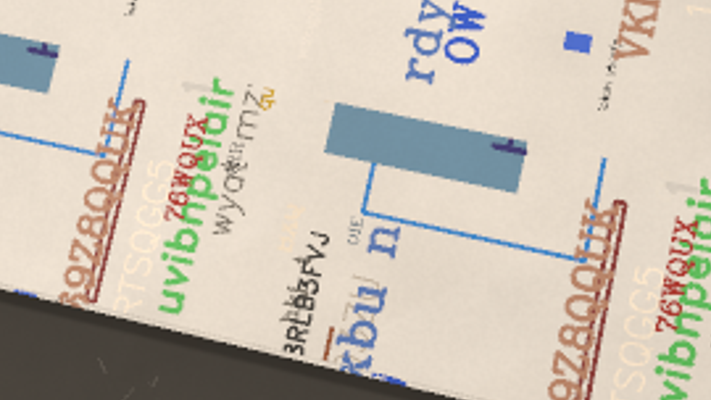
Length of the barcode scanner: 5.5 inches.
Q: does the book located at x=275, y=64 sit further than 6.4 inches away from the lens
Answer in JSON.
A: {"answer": false}
